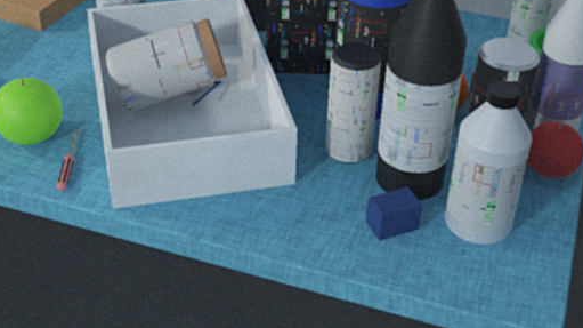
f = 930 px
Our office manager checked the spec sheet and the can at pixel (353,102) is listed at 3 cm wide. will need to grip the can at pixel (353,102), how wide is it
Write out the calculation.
Real size ≈ 3.0 cm (as stated)
No estimate is needed, so the answer is 3.0 cm.
